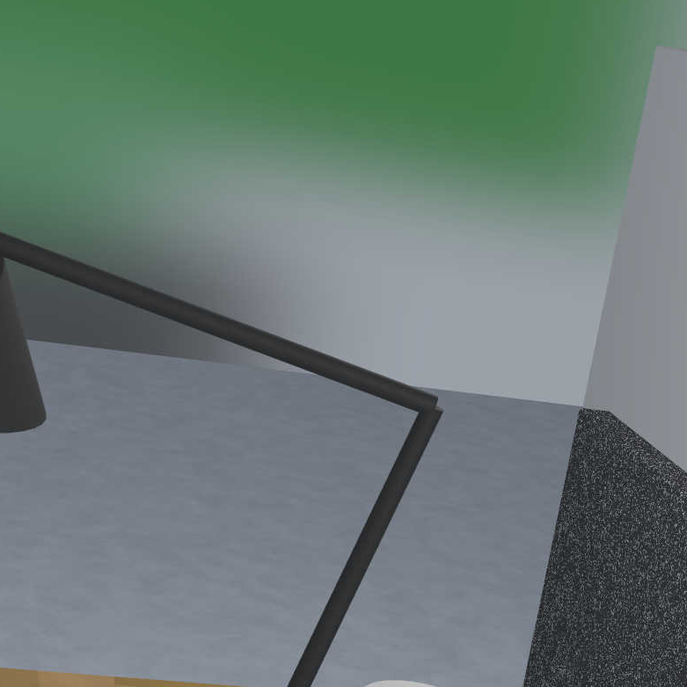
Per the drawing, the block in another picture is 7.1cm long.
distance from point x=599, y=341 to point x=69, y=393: 185.9cm
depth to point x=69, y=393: 482.1cm
